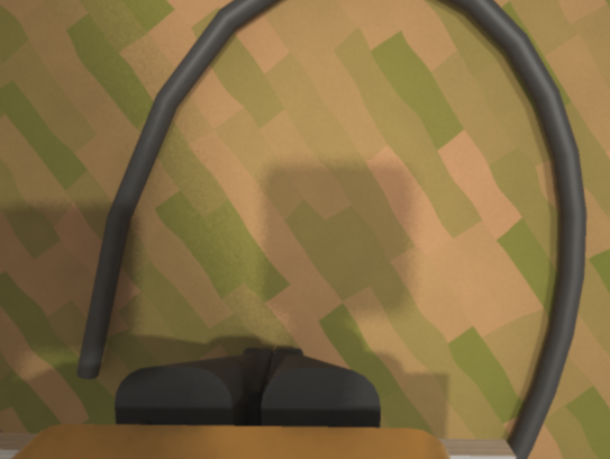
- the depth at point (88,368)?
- 13.1 cm
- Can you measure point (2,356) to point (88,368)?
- 2.8 cm
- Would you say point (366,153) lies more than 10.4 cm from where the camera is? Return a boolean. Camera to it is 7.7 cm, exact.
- false
